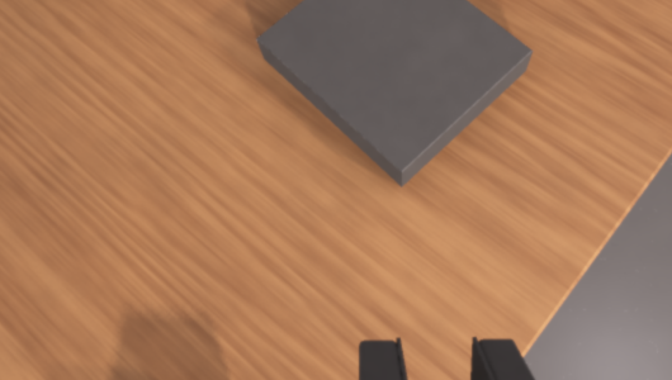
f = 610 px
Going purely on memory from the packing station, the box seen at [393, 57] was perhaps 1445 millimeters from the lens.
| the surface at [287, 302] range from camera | 359 millimeters |
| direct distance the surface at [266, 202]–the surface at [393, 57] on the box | 120 millimeters |
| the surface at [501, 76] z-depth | 367 millimeters |
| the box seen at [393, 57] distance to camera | 379 millimeters |
